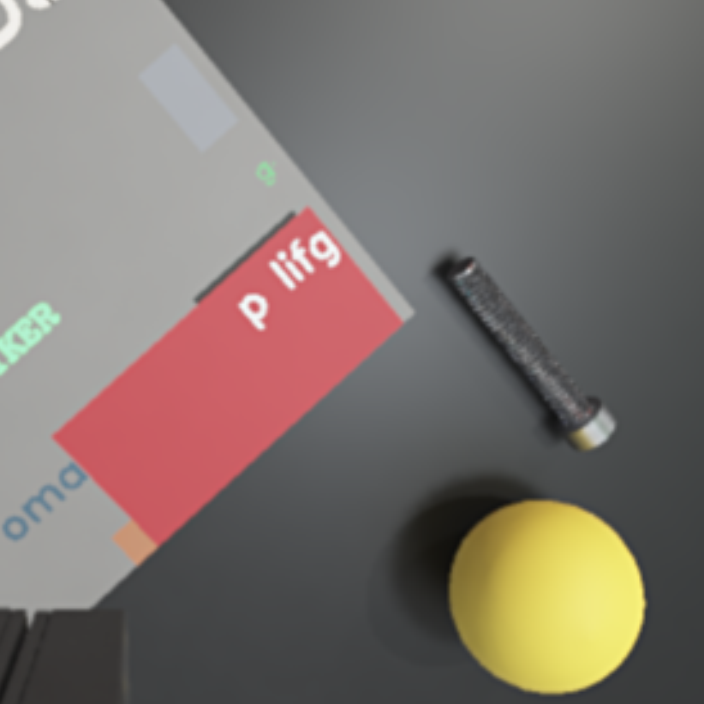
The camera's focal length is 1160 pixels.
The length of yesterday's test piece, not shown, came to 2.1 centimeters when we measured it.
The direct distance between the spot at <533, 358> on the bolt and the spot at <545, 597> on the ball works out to 5.5 centimeters.
